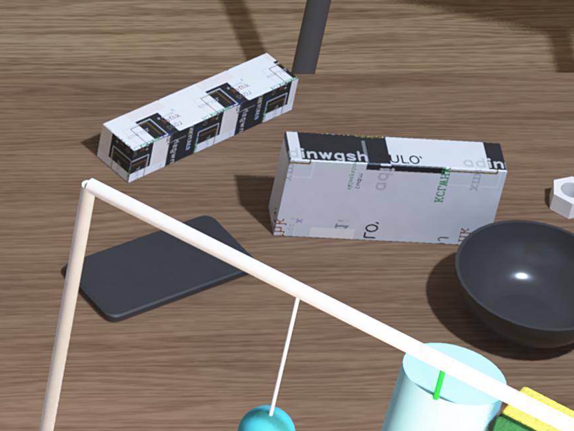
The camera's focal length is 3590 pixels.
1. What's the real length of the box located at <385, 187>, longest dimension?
0.6 feet.
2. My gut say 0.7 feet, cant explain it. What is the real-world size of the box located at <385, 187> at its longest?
0.6 feet.
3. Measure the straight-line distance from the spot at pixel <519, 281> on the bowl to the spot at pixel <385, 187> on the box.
0.4 feet.
